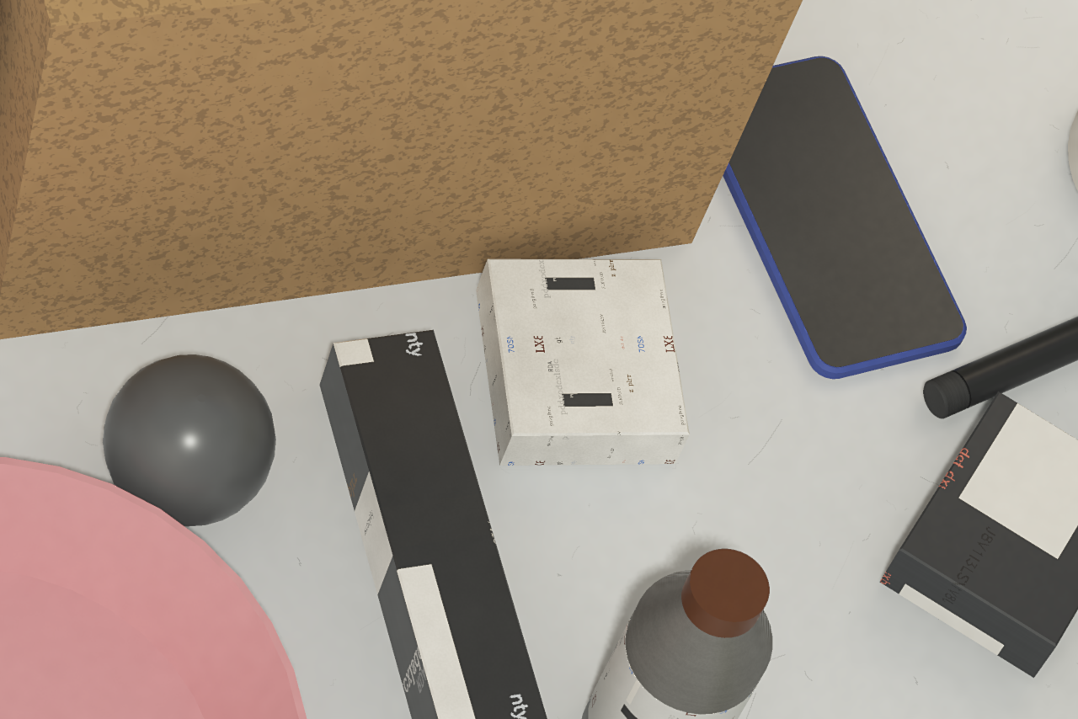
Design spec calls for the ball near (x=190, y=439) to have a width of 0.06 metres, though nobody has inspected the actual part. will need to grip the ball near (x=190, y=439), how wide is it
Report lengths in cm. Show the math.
Depth ~ 158.0 cm
Edge pixels: (118, 392), (266, 480)
Apparent span = sqrt((266 - 118)**2 + (480 - 392)**2) = 172 px
Focal length ~ 4120 px
True span = depth * apparent span / focal length = 158.0 * 172 / 4120 = 6.6 cm
